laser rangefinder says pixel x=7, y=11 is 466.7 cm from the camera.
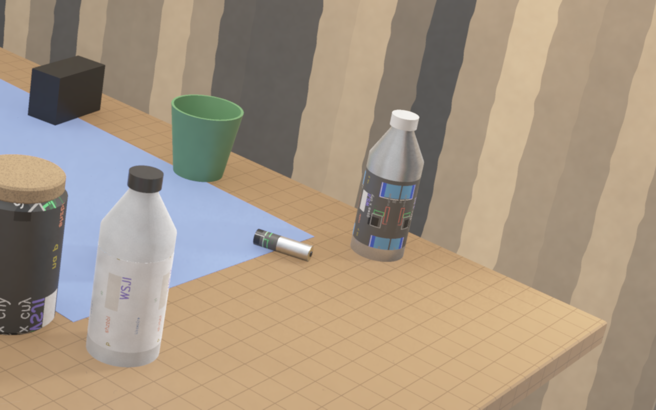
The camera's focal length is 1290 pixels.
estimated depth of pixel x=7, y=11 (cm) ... 466.7
